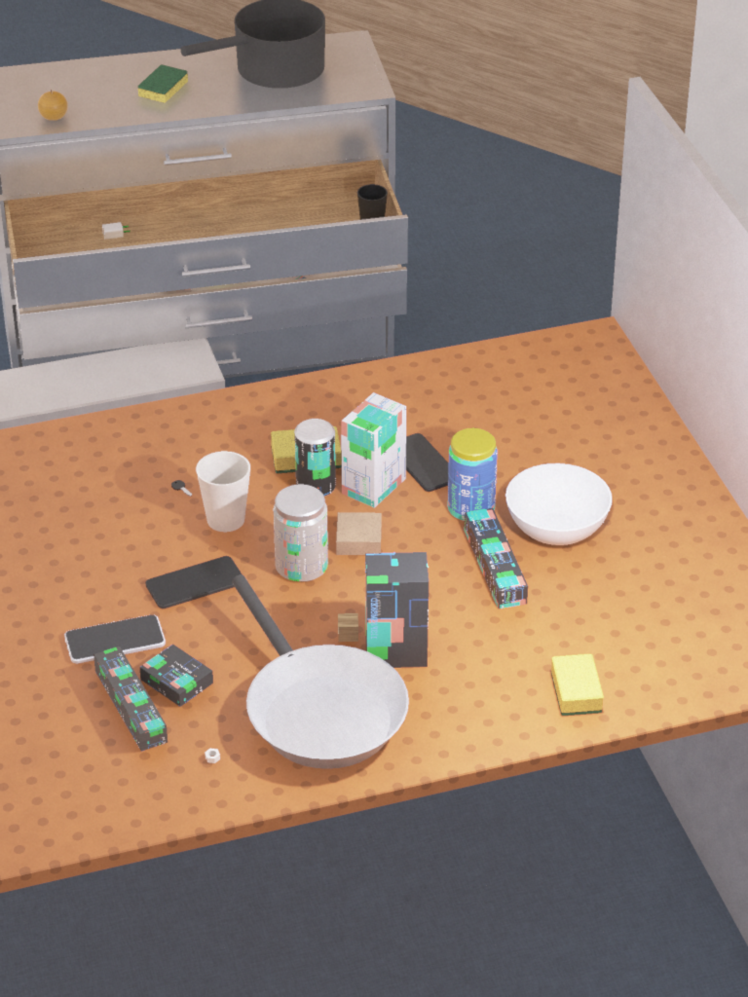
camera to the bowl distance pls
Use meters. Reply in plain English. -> 3.99 m or so.
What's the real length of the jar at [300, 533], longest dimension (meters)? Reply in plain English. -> I'd say 0.16 m.
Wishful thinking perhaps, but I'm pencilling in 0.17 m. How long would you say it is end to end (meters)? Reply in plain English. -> Roughly 0.16 m at its longest.
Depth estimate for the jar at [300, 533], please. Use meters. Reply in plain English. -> That's 3.79 m.
